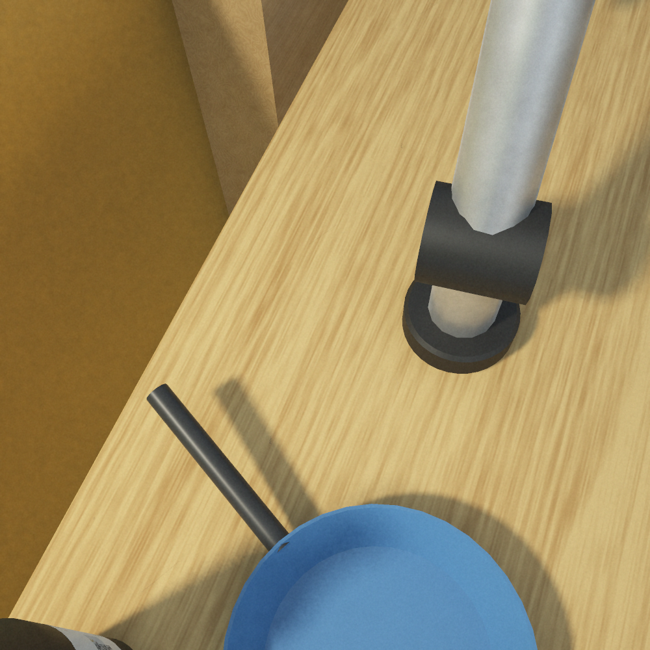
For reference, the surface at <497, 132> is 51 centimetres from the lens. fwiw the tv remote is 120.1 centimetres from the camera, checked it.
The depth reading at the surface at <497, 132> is 51 centimetres.
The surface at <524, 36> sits 46.8 centimetres from the camera.
